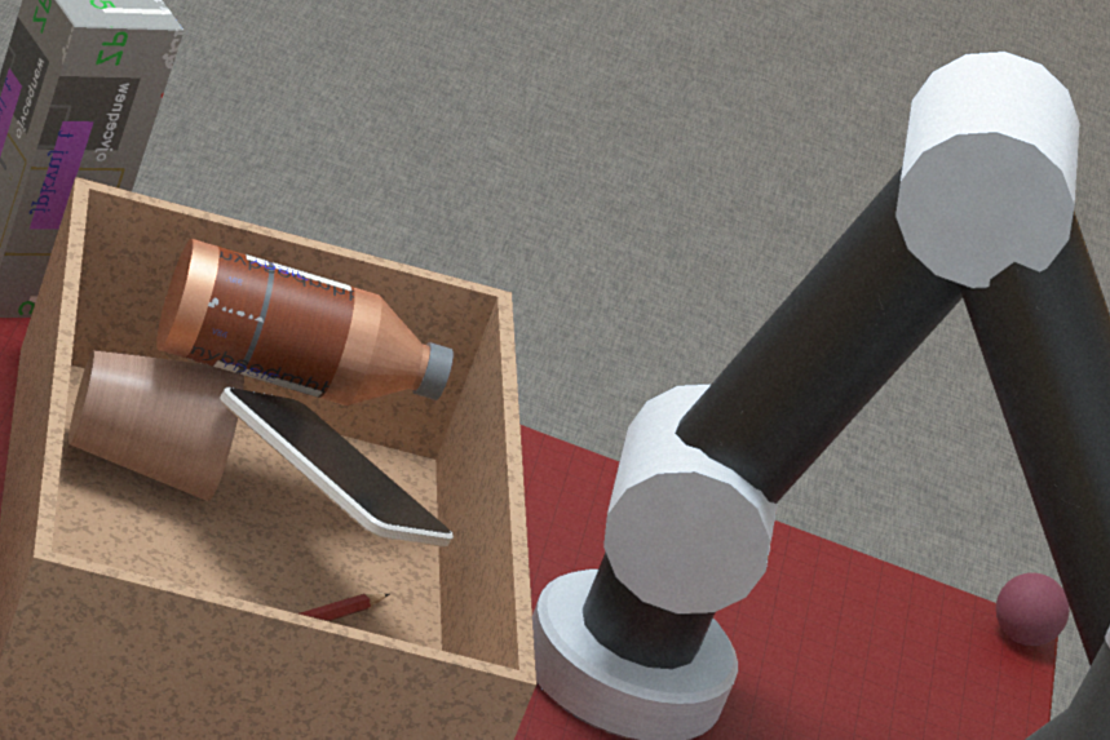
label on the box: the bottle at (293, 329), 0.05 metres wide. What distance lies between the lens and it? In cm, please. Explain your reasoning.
True span = 5.0 cm (your figure)
Opposite edges: (291, 389), (324, 279)
Span in pixels = √((324 − 291)² + (389 − 279)²) = 115 px
Focal length ≈ 4350 px
Depth = focal length × true span / span in pixels = 4350 × 5.0 / 115 = 189.1 cm
